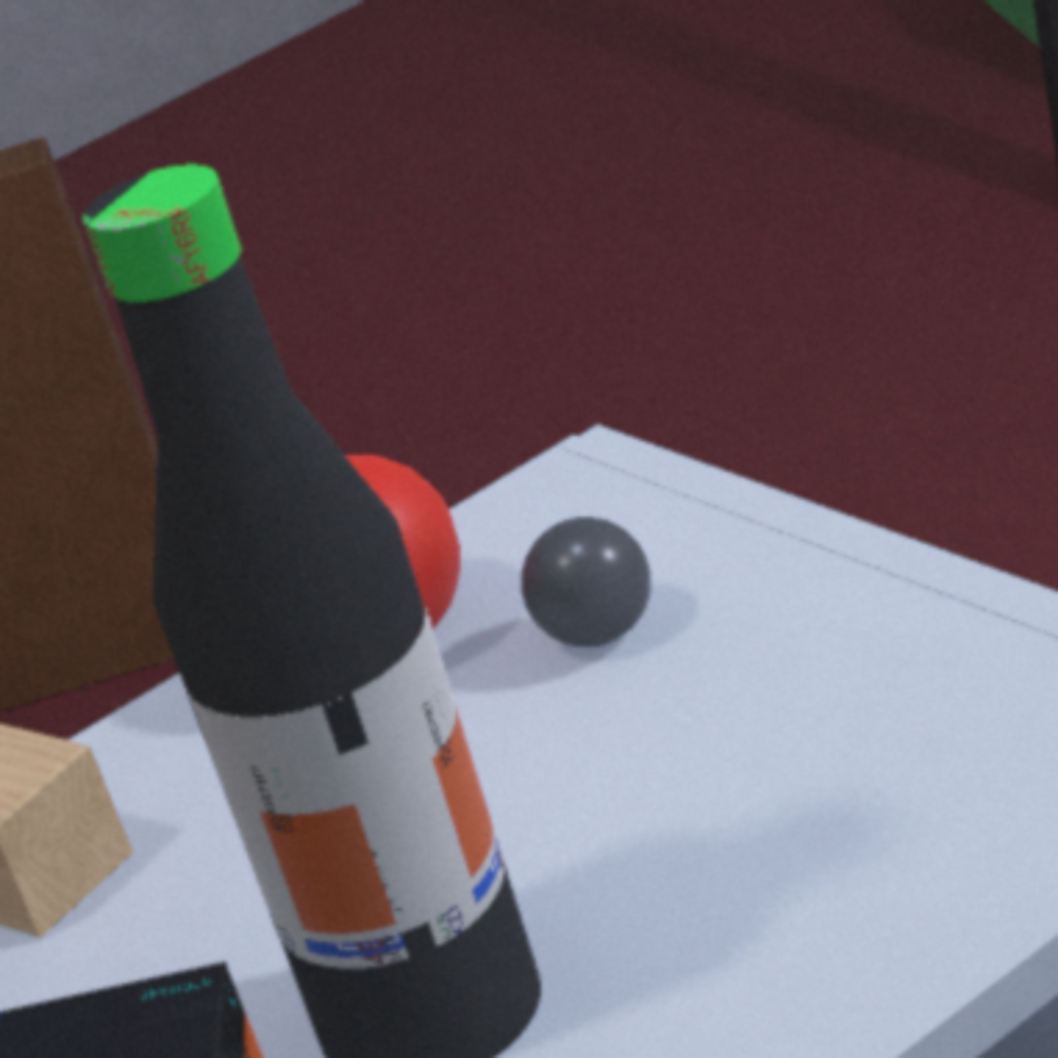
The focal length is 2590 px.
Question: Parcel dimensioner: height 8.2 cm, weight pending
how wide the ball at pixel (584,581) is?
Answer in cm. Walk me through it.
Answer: Depth ≈ 77.5 cm
Edges: (520, 581), (651, 581)
Apparent size = 651 - 520 = 131 px
Real size = depth * apparent size / focal length = 77.5 * 131 / 2590 = 3.9 cm
